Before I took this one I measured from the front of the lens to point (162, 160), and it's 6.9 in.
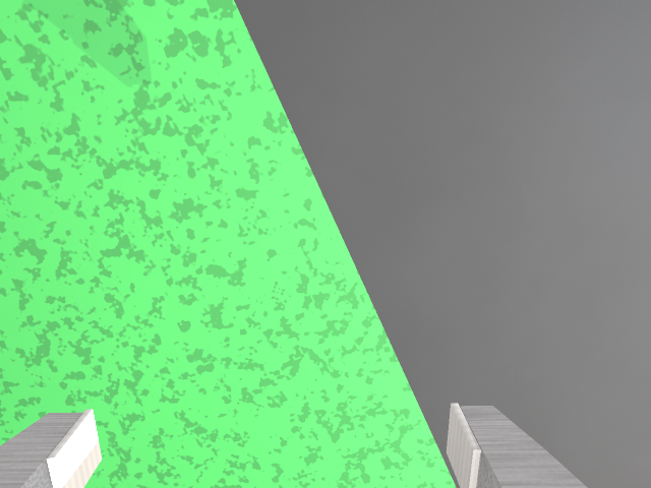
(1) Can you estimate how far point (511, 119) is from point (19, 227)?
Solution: 8.4 in.
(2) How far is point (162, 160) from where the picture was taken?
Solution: 6.9 in.
